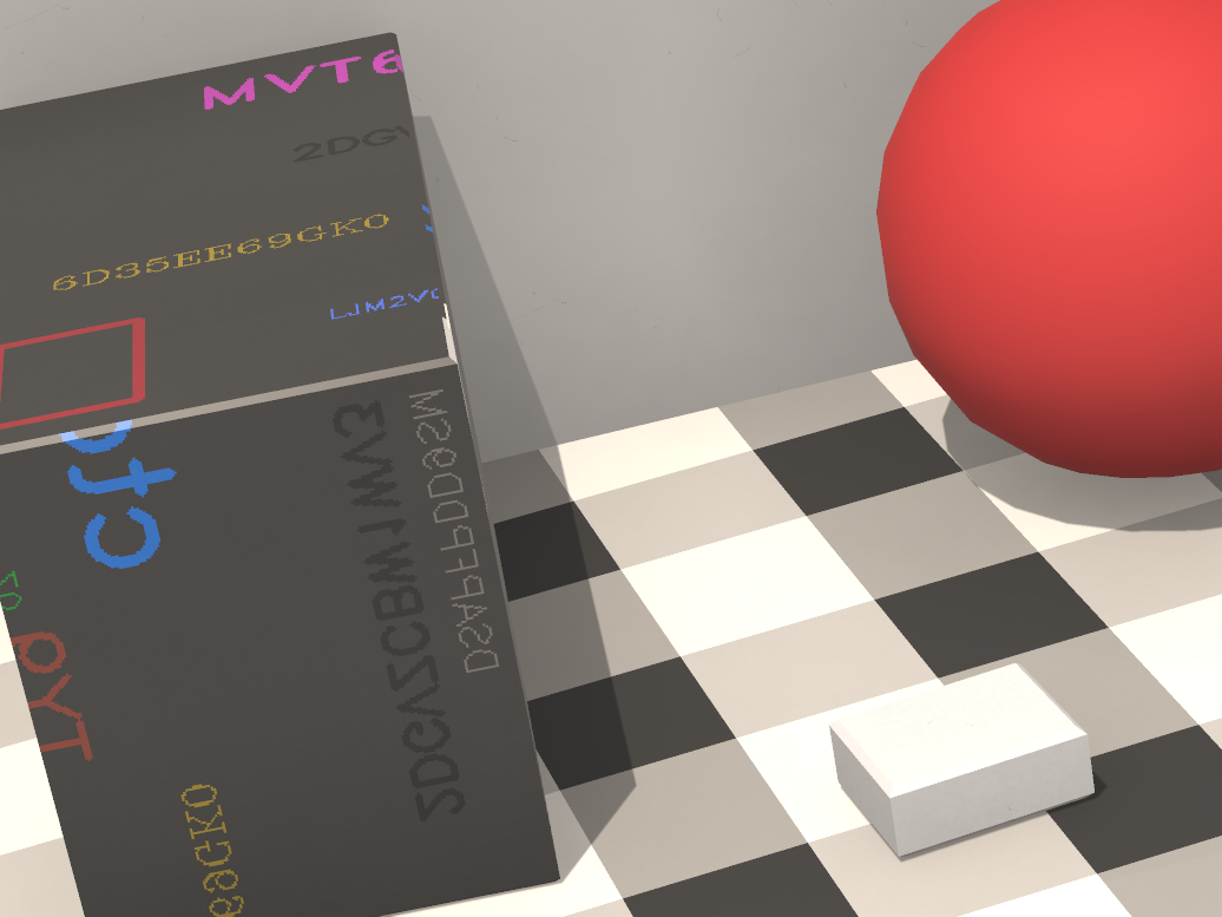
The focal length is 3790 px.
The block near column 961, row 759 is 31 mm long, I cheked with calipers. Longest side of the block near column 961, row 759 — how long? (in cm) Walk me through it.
Real span ≈ 3.1 cm (given)
So the length is 3.1 cm.
